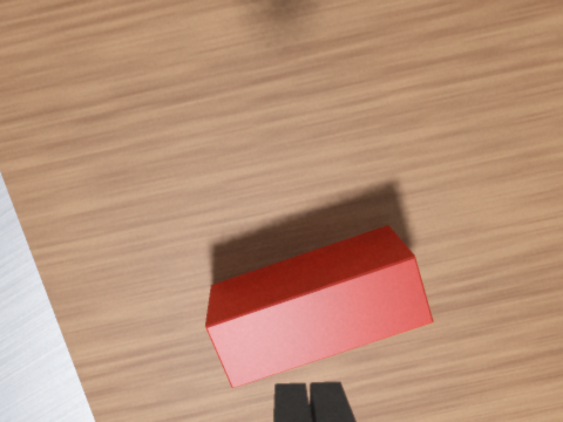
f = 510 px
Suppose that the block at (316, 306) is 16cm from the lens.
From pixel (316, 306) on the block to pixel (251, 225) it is 4.1cm.
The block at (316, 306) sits 16cm from the camera.
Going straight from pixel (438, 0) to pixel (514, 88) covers 4.1cm.
